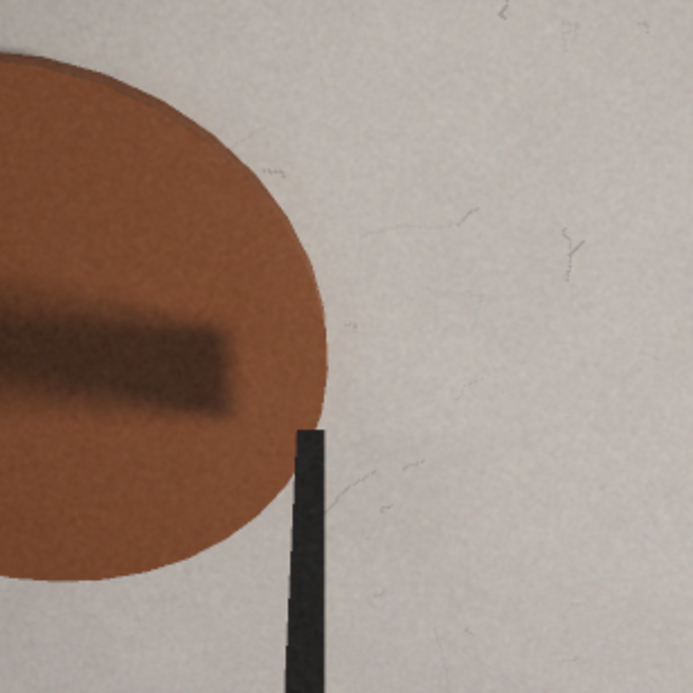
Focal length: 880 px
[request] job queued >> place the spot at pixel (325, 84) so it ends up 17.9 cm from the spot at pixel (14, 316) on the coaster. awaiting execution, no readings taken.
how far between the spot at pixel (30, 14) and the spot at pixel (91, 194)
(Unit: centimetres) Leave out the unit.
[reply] 2.2
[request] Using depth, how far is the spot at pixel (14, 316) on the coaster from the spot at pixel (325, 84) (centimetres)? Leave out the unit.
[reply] 5.2
